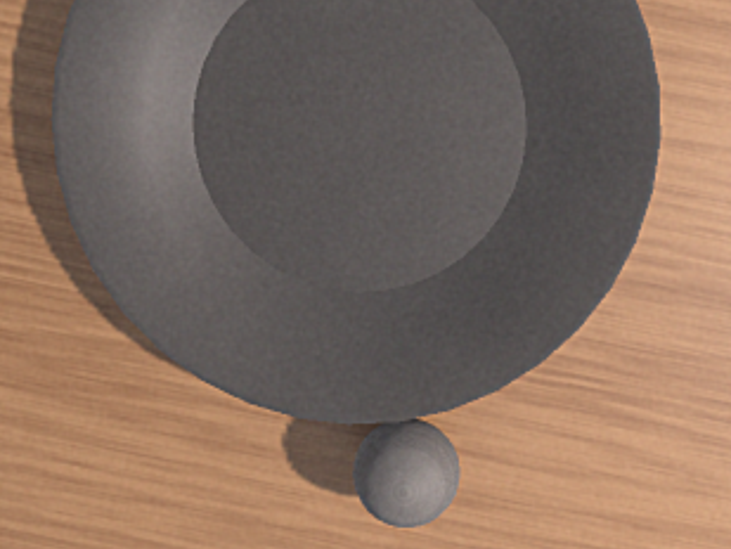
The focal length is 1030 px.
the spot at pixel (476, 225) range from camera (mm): 412
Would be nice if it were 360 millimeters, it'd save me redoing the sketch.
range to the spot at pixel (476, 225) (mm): 412
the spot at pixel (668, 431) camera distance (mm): 425
